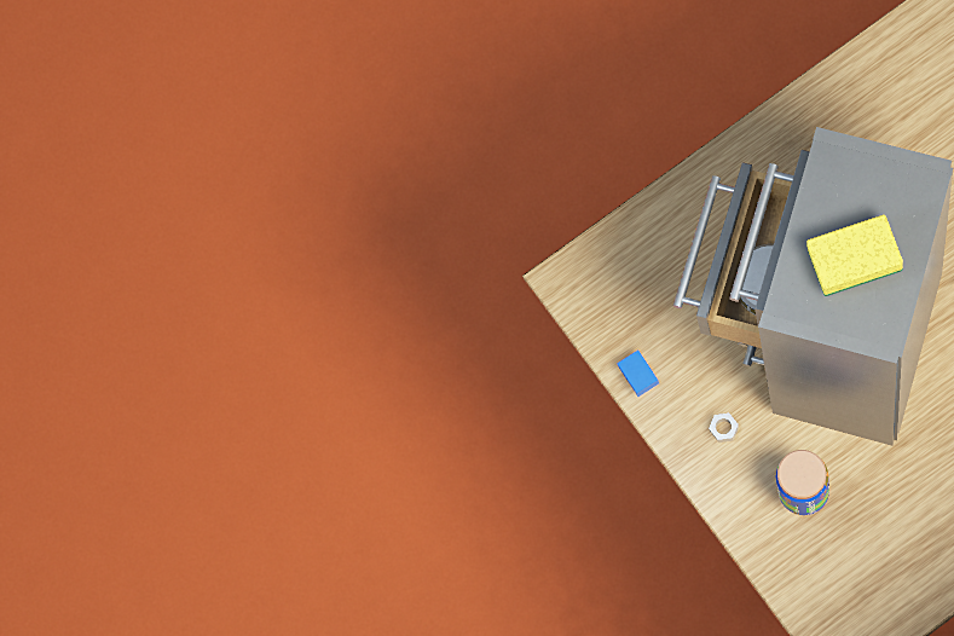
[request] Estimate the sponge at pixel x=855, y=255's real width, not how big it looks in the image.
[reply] 0.06 m
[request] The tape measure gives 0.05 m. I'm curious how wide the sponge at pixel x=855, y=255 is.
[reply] 0.05 m
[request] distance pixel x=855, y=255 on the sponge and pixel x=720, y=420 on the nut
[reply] 0.37 m
